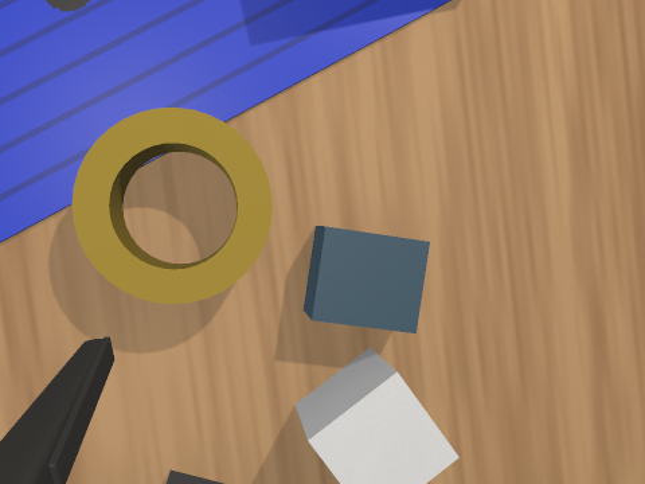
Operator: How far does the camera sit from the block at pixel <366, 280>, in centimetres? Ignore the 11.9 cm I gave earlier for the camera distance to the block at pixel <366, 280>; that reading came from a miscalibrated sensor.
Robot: 15.6 cm
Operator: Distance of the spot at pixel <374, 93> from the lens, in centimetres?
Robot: 17.3 cm
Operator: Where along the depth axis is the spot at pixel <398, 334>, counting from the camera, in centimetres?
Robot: 17.7 cm
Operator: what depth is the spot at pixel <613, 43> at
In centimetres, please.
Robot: 18.5 cm
